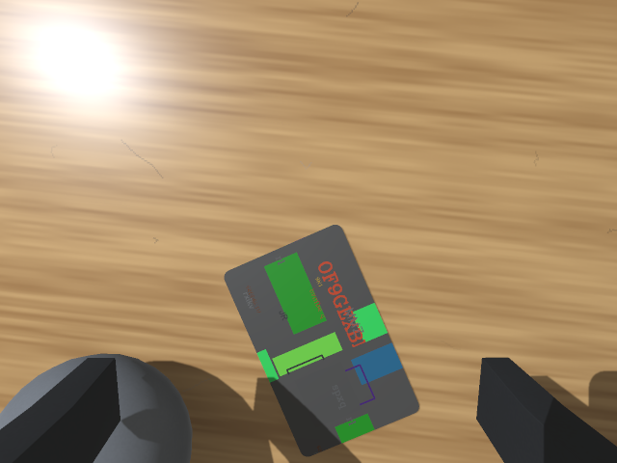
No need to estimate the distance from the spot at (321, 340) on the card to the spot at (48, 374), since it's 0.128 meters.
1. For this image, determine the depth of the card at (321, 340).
Roughly 0.237 meters.
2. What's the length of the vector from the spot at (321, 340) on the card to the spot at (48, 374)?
0.128 meters.
